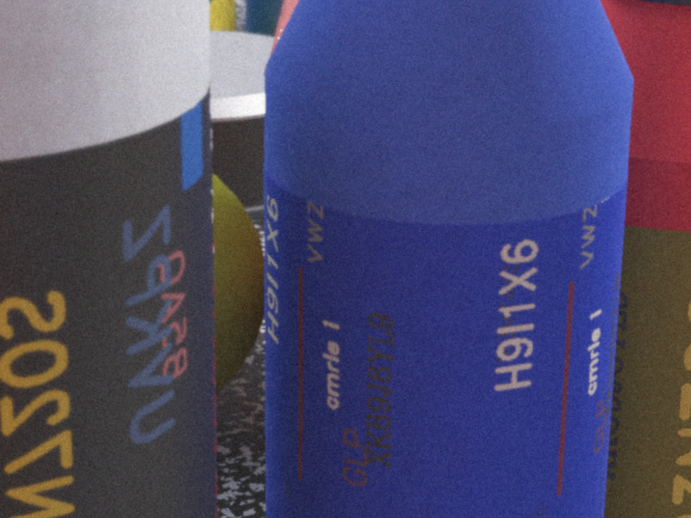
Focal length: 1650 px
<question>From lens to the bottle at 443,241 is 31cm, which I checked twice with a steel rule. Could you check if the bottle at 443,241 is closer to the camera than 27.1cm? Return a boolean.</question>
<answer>false</answer>
